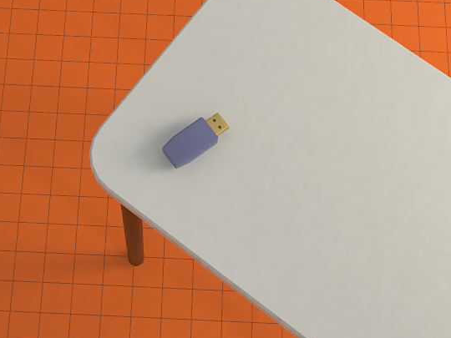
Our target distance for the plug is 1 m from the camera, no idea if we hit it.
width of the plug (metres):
0.012
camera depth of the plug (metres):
0.374
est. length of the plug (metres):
0.029
